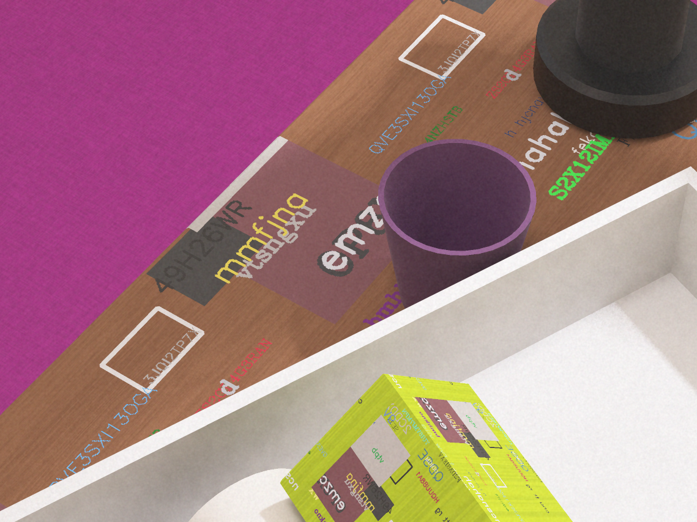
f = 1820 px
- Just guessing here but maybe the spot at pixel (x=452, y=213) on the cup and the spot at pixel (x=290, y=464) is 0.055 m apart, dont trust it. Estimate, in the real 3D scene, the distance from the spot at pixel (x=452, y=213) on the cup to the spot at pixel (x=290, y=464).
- 0.172 m
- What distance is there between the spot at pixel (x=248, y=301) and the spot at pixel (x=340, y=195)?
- 0.092 m
